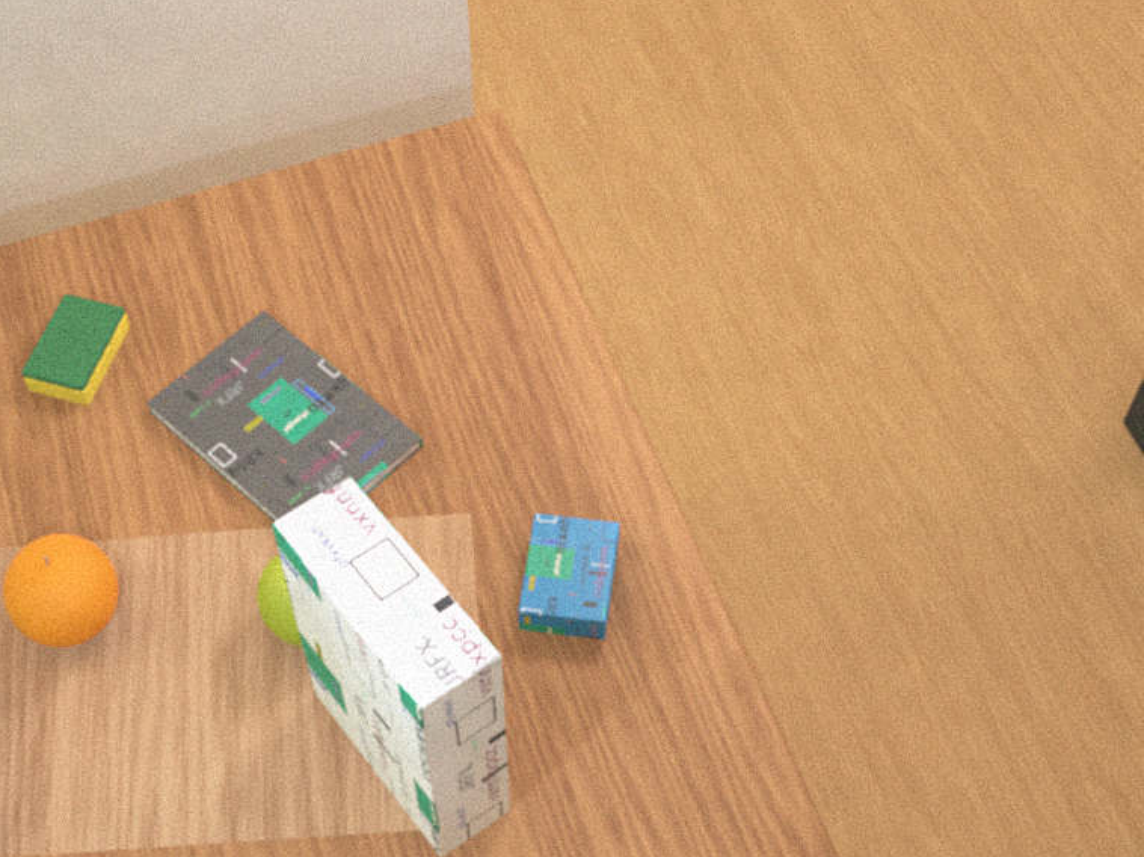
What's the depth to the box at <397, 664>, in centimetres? 106.2
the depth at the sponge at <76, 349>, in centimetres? 147
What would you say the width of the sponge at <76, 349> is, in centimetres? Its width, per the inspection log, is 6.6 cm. 6.6
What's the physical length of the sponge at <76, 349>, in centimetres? 9.5
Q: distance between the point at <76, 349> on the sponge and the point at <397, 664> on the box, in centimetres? 56.6
